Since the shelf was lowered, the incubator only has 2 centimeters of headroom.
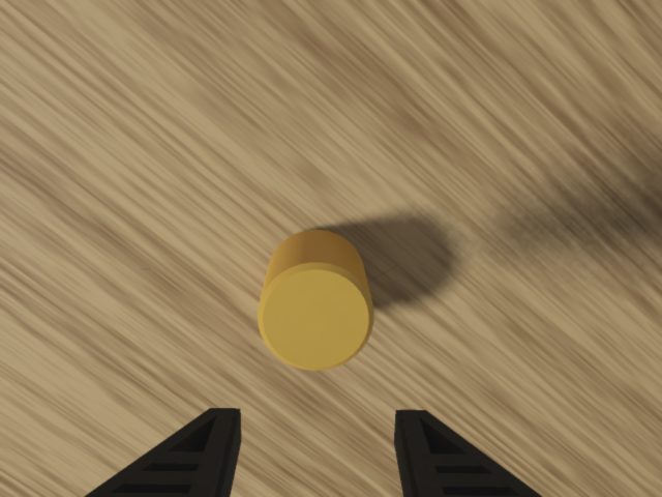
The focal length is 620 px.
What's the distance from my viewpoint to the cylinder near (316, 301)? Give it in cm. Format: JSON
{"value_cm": 14.9}
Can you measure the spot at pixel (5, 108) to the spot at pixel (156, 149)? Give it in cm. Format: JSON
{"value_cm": 4.1}
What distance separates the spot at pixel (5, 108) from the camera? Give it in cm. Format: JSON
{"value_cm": 16.7}
